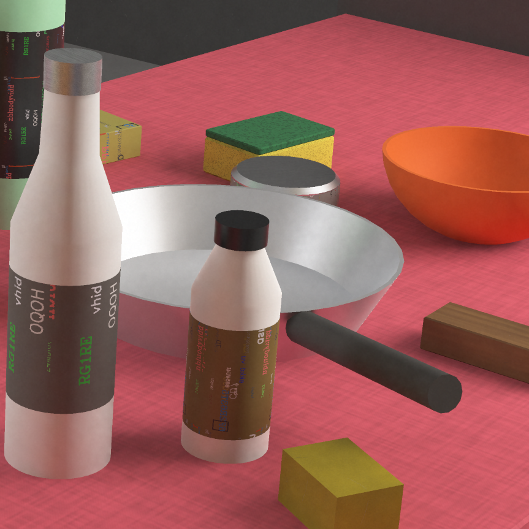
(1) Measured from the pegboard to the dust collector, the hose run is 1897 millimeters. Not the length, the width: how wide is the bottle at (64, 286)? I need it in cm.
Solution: 5.9
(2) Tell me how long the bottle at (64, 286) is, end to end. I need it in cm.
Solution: 23.5
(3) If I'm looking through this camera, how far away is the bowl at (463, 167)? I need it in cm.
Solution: 147.4
